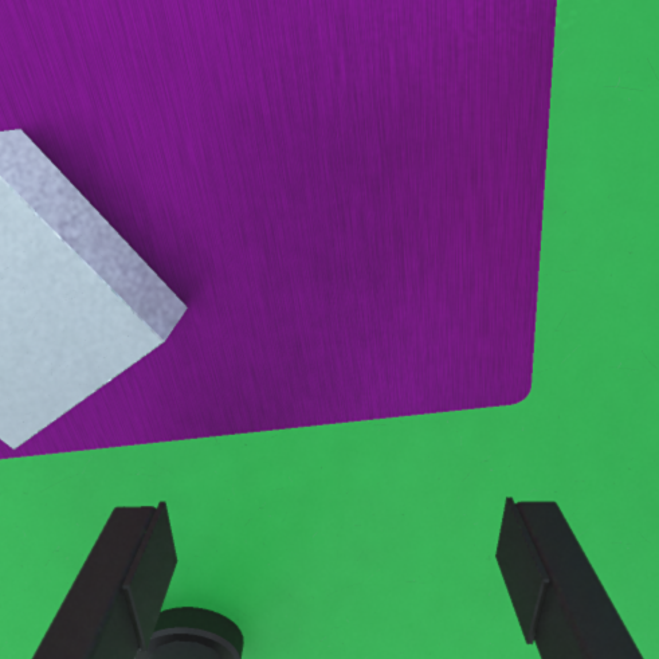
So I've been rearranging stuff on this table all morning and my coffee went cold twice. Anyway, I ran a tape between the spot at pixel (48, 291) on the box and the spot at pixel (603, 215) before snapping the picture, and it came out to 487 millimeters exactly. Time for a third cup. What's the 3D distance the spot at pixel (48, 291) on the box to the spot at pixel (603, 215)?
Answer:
487 millimeters
